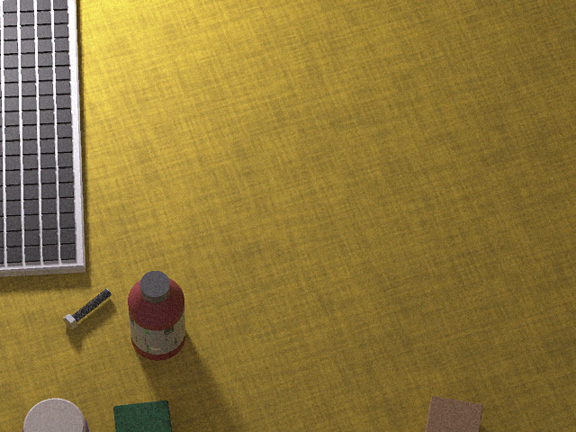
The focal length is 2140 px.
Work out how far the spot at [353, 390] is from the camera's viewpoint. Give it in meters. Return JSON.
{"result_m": 2.22}
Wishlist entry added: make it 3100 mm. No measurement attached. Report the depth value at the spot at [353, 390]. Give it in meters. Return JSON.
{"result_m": 2.22}
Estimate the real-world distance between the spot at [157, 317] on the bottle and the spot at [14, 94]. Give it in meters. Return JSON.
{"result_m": 0.36}
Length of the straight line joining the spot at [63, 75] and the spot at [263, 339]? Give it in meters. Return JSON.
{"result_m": 0.39}
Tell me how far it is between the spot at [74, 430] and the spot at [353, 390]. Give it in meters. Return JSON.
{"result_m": 0.32}
